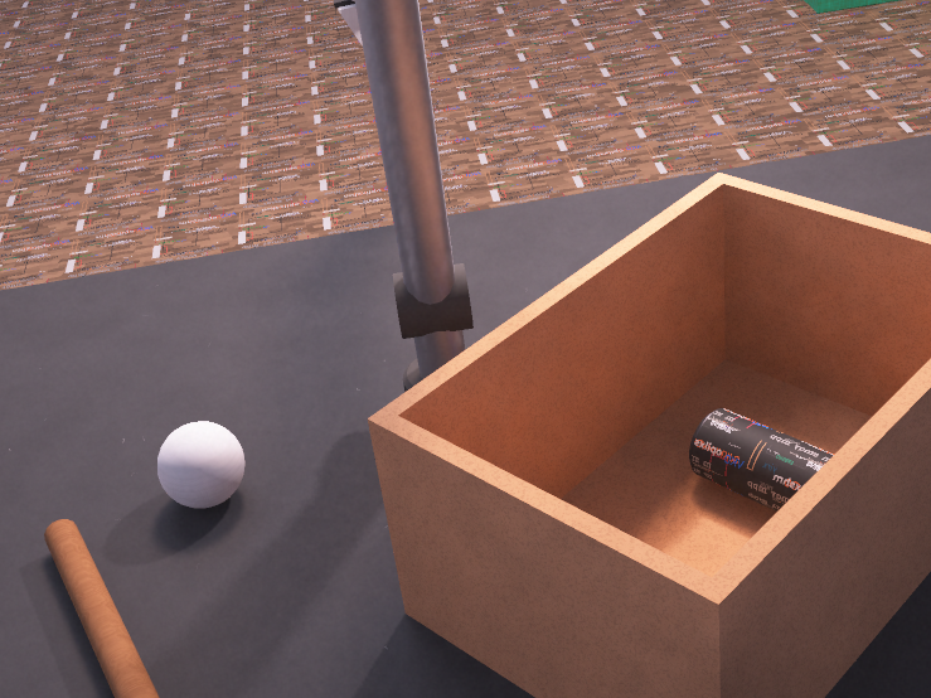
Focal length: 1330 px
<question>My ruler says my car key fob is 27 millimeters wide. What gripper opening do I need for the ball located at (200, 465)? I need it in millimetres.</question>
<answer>approx. 64 millimeters</answer>
